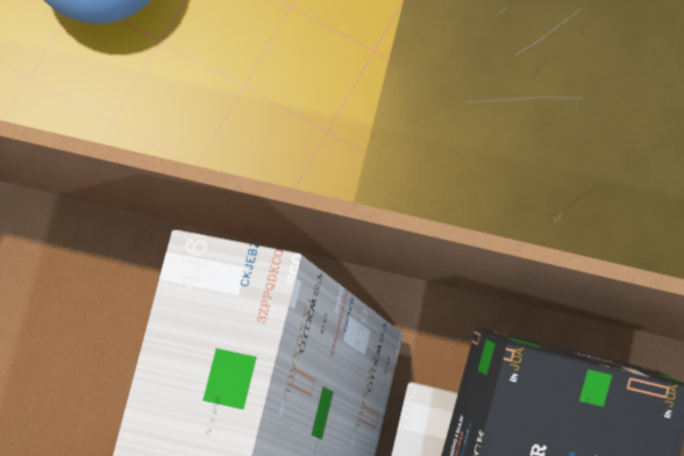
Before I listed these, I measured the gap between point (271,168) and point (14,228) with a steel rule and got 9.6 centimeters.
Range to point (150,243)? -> 63.3 centimeters.
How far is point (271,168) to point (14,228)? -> 9.6 centimeters.
